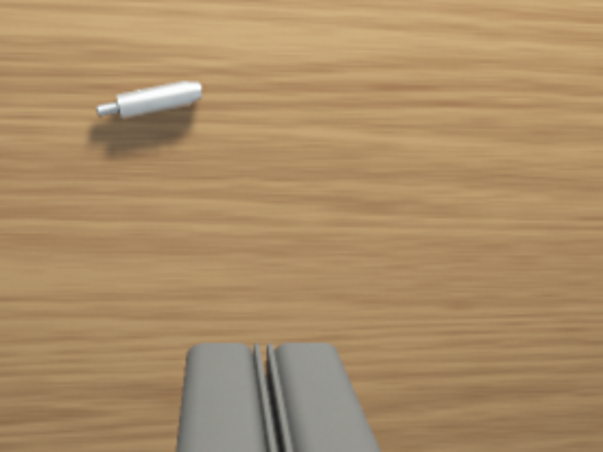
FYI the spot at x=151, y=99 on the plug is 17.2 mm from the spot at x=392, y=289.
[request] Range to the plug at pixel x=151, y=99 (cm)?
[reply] Roughly 37.7 centimetres from the viewpoint.
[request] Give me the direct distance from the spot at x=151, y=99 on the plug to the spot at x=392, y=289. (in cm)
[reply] 17.2 mm can't be right. It looks like about 17.2 centimetres.
